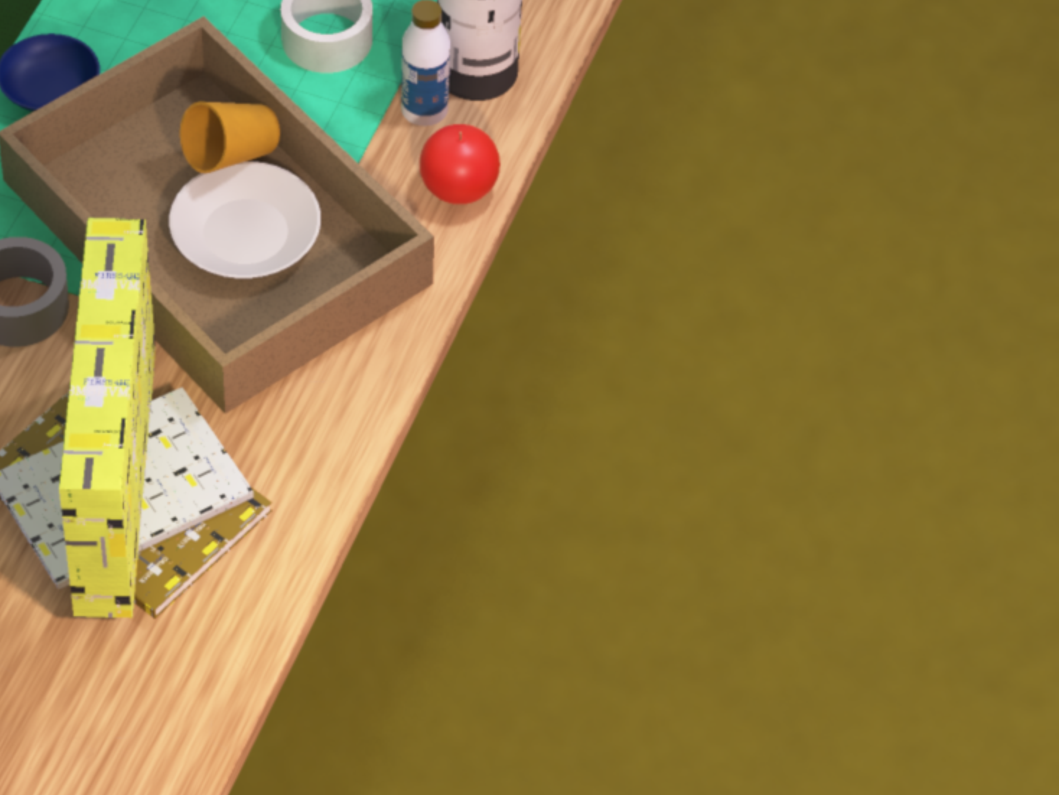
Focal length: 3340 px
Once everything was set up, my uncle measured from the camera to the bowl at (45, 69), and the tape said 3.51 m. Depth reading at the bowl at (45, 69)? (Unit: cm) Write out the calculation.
Depth = 351.0 cm (from the question)
So the depth is 351.0 cm.
